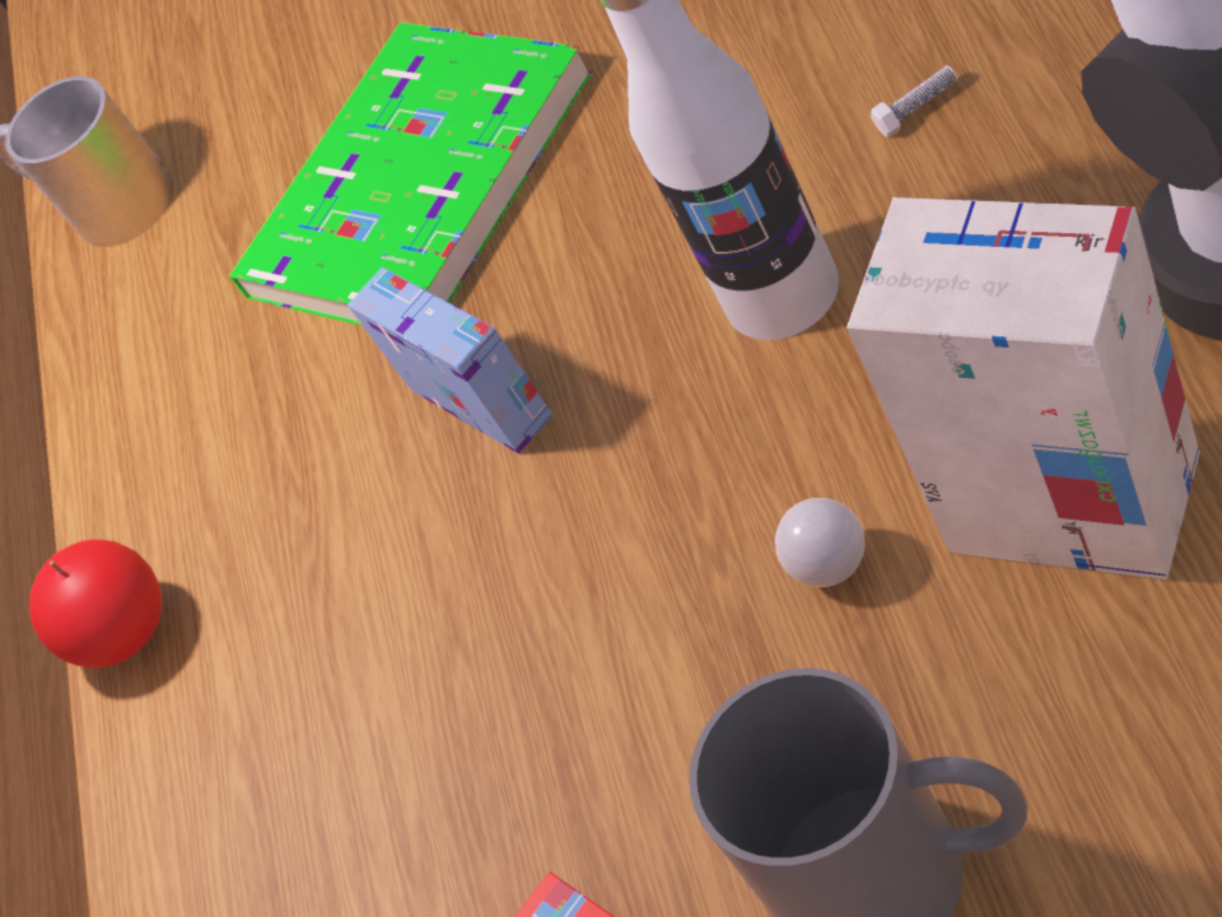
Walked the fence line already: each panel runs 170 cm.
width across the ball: 3.8 cm
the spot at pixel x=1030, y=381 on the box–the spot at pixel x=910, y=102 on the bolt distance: 32.6 cm
